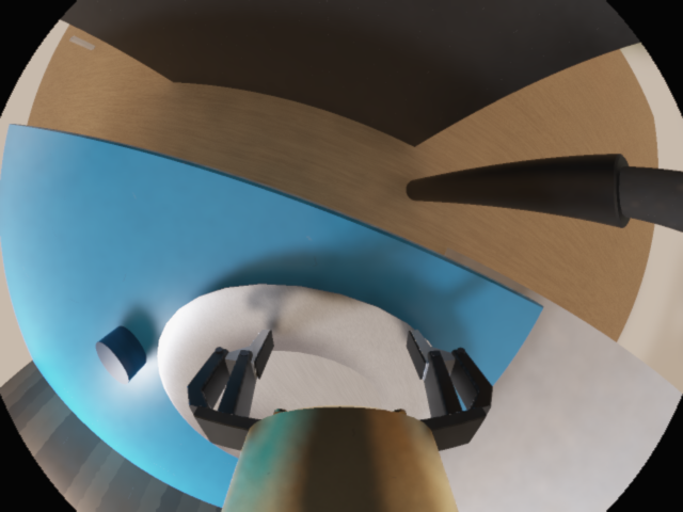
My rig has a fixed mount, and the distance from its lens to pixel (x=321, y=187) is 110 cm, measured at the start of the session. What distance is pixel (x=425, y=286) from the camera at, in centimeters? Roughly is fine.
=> 18
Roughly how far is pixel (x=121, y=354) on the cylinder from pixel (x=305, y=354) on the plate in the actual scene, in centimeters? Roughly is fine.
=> 22
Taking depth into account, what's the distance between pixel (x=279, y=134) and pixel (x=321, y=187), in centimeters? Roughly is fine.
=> 36
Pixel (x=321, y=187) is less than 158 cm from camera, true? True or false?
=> true
